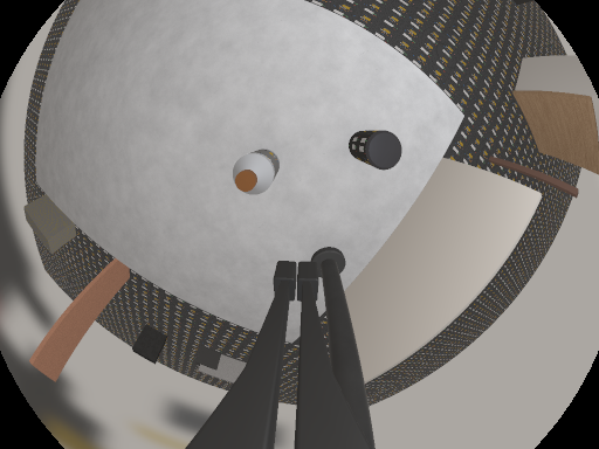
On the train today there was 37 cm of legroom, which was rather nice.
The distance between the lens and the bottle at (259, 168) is 29 cm.
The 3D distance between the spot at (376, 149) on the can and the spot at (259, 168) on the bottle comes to 18.5 cm.
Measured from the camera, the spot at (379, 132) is 27.8 cm away.
